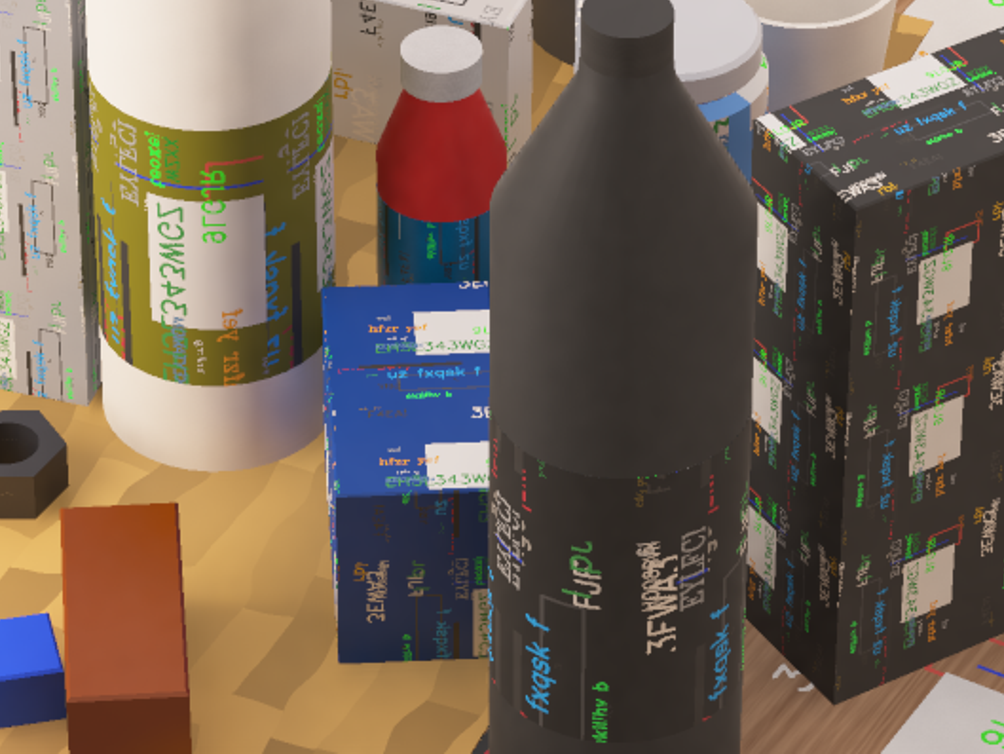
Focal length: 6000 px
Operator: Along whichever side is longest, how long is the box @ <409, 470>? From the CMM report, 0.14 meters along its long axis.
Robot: 0.14 meters
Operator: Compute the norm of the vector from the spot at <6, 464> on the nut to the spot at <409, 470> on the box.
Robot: about 0.18 meters
